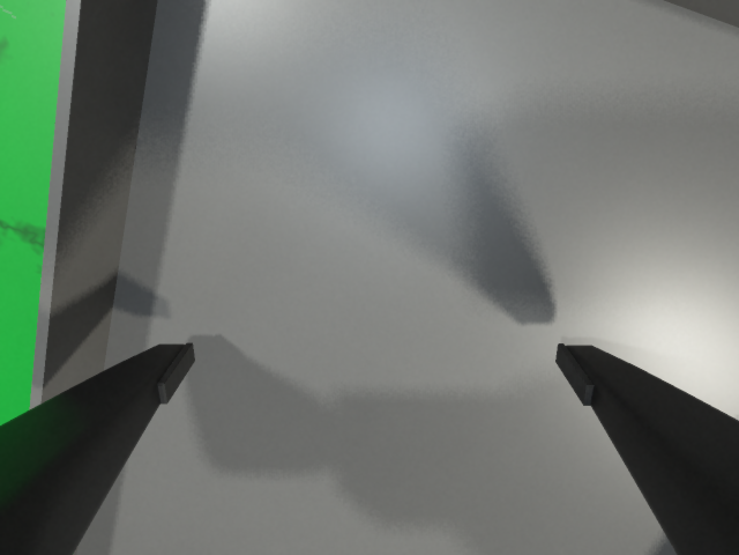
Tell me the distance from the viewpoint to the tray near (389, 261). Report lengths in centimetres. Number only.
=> 12.7
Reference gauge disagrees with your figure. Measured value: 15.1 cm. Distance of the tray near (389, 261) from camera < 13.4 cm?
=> No
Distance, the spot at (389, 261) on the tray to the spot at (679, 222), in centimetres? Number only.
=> 8
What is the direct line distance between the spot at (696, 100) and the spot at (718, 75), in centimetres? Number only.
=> 0.7
